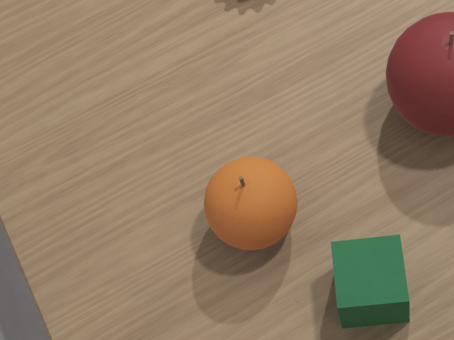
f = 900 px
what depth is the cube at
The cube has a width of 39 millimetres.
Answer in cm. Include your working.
Physical span = 3.9 cm (given)
Opposite edges: (335, 285), (405, 278)
Span in pixels = √((405 - 335)² + (285 - 278)²) = 70 px
Distance = focal length × physical span / span in pixels = 900 × 3.9 / 70 = 50.1 cm
